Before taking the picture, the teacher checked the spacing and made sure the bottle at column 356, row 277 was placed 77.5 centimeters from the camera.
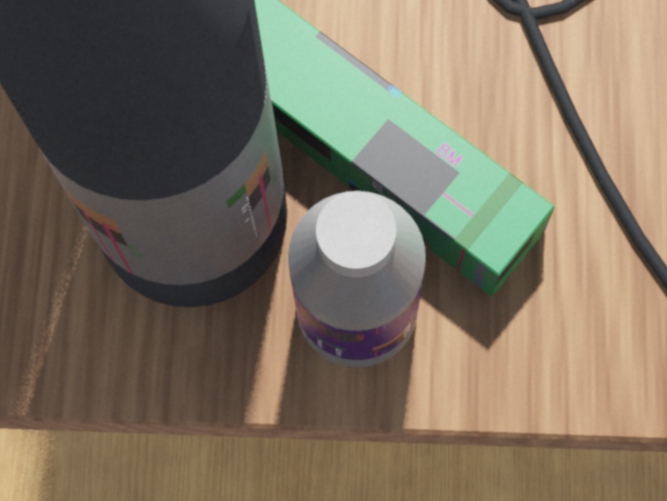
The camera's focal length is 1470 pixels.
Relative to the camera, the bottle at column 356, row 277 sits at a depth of 77.5 centimeters.
